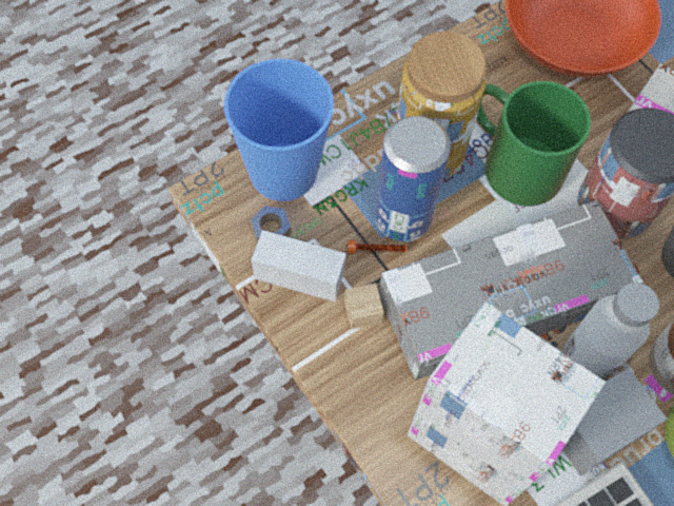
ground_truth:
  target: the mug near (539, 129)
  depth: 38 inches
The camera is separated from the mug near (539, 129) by 38 inches.
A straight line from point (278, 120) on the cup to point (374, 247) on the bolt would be 6.6 inches long.
